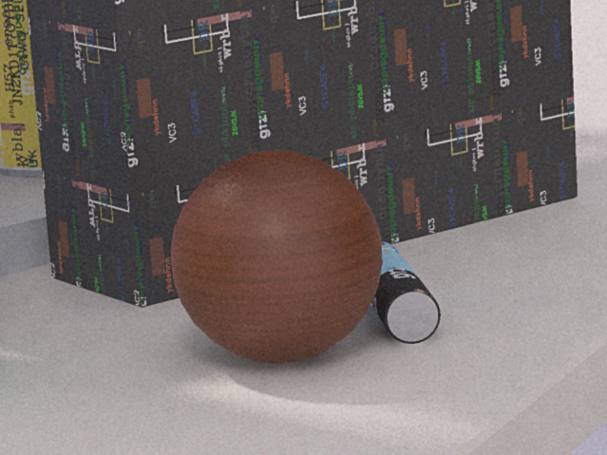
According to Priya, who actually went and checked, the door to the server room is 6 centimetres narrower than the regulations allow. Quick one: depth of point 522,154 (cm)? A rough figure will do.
98
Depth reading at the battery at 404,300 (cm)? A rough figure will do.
82
